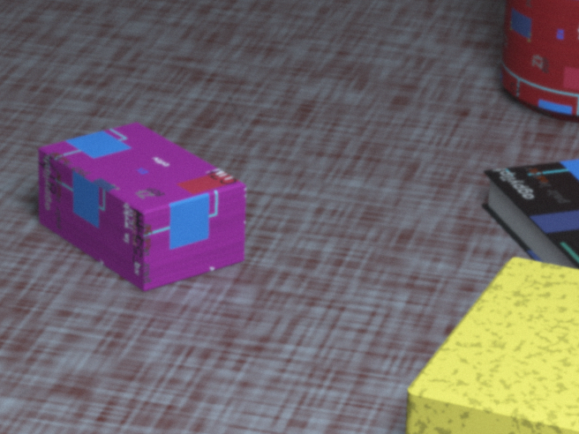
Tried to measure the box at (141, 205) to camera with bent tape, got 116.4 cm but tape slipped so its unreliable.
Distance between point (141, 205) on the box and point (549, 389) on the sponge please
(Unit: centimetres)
17.2 cm

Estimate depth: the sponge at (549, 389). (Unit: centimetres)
74.6 cm

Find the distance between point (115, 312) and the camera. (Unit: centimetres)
84.7 cm

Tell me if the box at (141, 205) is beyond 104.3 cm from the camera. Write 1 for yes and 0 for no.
0

